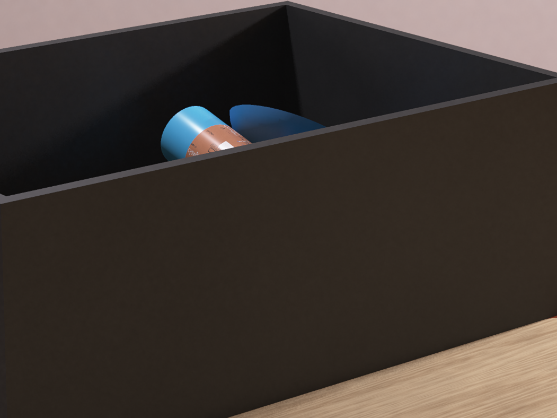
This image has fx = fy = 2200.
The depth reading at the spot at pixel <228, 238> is 1.72 m.
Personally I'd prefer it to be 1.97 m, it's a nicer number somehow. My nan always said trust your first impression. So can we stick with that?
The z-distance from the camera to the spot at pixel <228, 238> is 1.72 m.
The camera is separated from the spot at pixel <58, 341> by 1.63 m.
